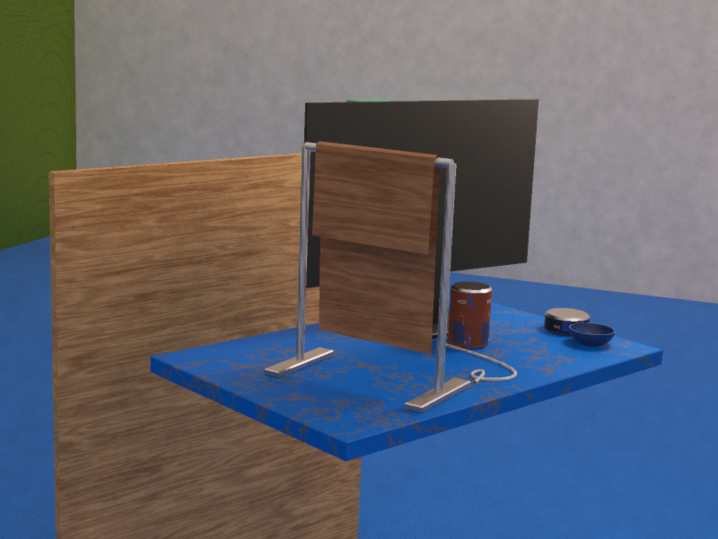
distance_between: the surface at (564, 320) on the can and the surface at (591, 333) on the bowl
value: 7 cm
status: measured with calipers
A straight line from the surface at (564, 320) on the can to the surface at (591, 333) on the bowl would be 7 cm long.
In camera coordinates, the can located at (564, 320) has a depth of 274 cm.
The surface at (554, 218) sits 691 cm from the camera.
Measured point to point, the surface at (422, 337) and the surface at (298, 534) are 130 cm apart.
